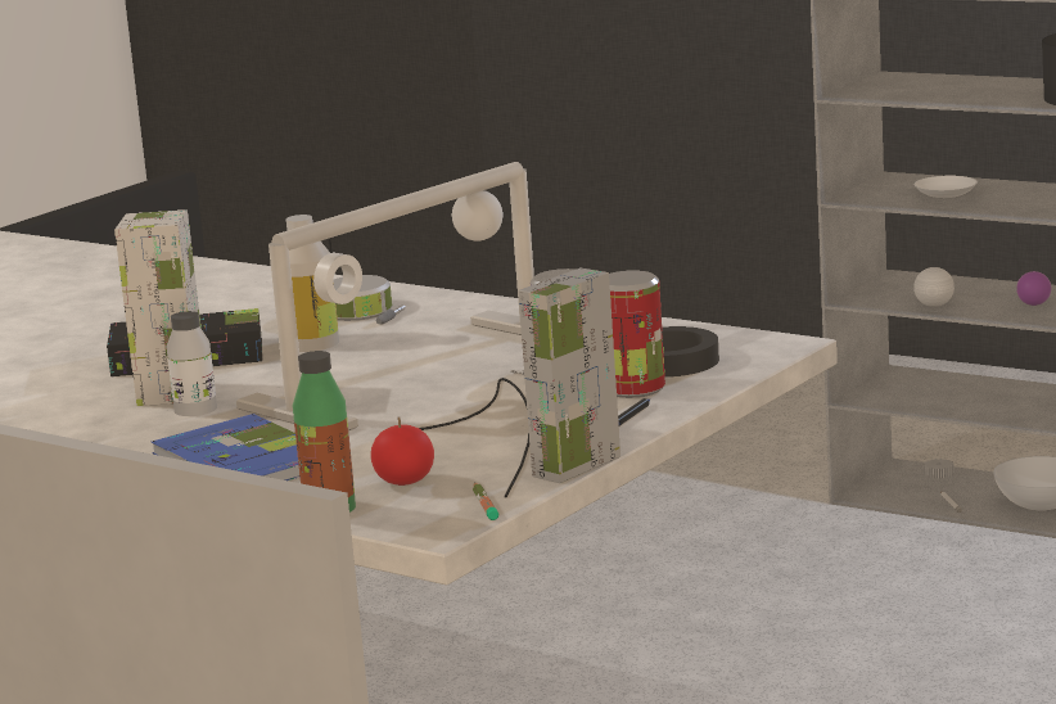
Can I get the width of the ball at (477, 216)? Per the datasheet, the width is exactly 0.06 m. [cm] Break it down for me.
Actual size: about 6.0 cm (as stated)
Answer: 6.0 cm
